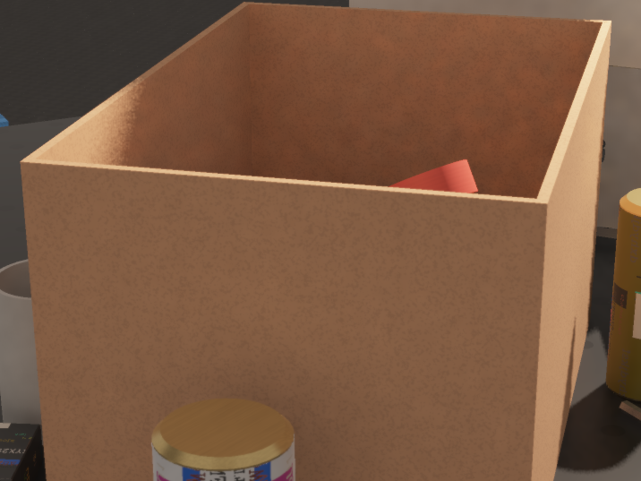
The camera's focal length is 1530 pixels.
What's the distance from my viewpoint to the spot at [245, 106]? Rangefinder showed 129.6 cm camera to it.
129.6 cm.
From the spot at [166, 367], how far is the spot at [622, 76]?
~66.8 cm.
